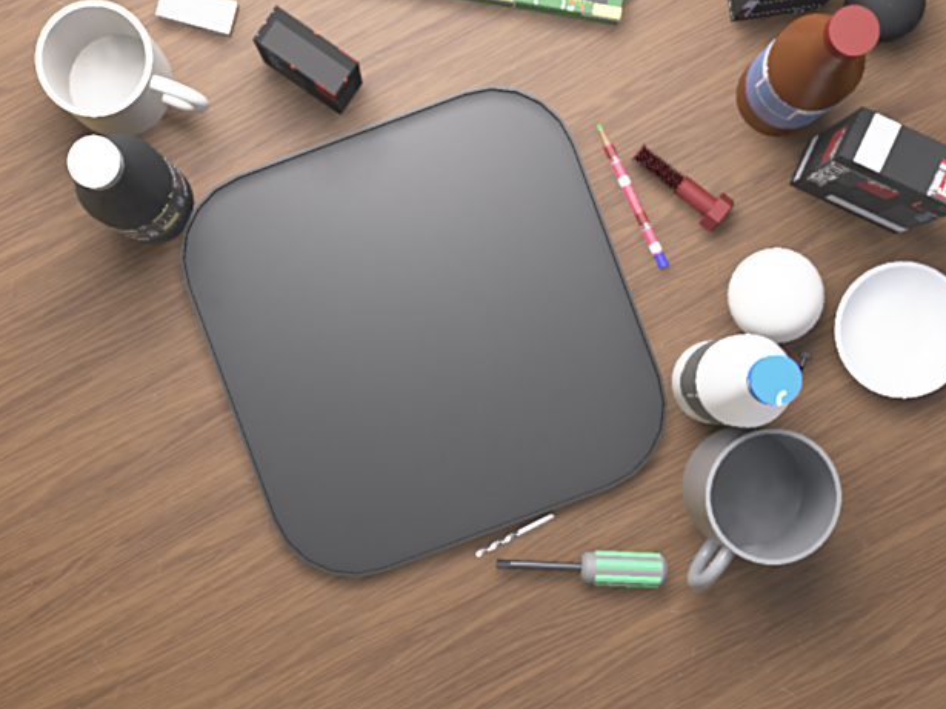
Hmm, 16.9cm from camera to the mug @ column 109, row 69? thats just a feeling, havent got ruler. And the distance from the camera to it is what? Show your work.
Actual size ≈ 10.2 cm
Edges: (56, 14), (152, 126)
Apparent size = sqrt((152 - 56)^2 + (126 - 14)^2) = 148 px
Focal length ≈ 1770 px
Distance = focal length * actual size / apparent size = 1770 * 10.2 / 148 = 122.0 cm
